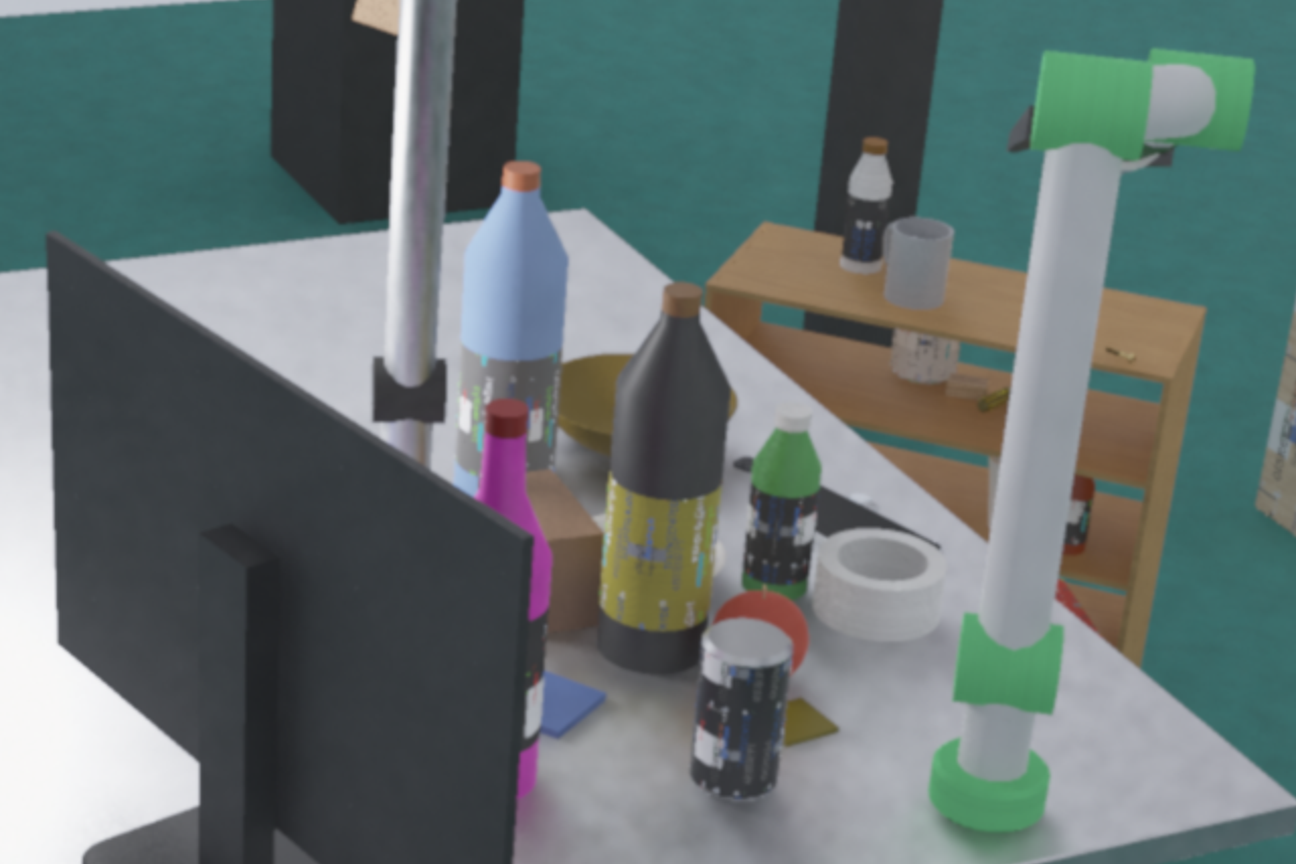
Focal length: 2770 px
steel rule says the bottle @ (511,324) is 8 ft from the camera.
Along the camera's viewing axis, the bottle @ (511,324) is 8 ft out.
